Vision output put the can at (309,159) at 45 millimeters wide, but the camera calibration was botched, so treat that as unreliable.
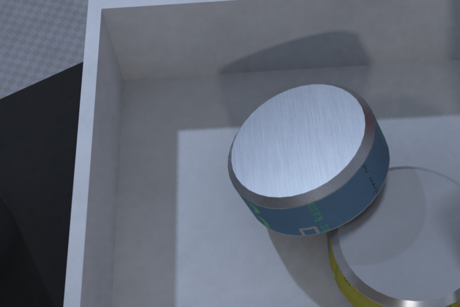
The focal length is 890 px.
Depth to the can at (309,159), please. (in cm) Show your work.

True size ≈ 8.2 cm
Edge pixels: (245, 203), (374, 116)
Size in the image = sqrt((374 - 245)^2 + (203 - 116)^2) = 156 px
Depth = focal length * true size / size in the image = 890 * 8.2 / 156 = 46.8 cm
